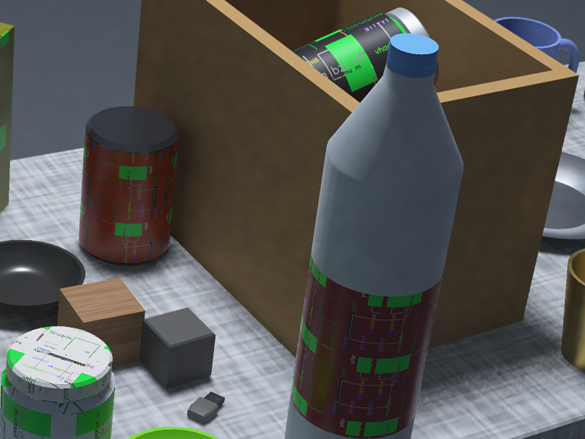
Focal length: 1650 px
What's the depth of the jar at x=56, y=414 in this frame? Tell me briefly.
Roughly 103.5 centimetres from the viewpoint.
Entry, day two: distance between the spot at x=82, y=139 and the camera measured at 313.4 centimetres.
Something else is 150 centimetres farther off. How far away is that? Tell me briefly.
That would be 463.4 centimetres.
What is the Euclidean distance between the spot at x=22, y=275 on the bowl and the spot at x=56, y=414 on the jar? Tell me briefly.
I get 28.1 centimetres.
